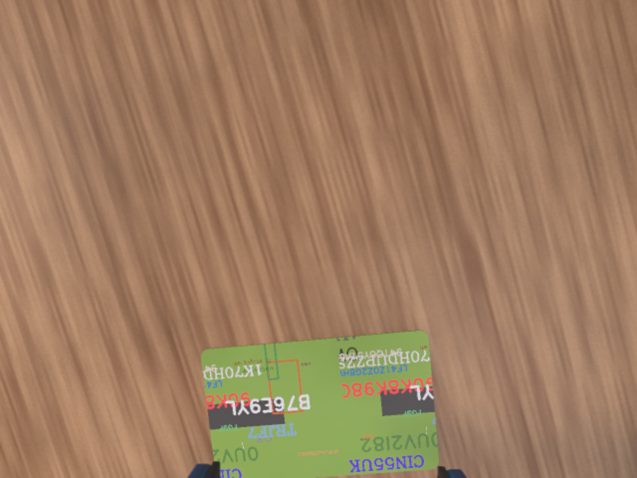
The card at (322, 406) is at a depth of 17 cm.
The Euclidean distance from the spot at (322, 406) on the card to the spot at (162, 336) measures 6.3 cm.
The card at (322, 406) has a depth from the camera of 17 cm.
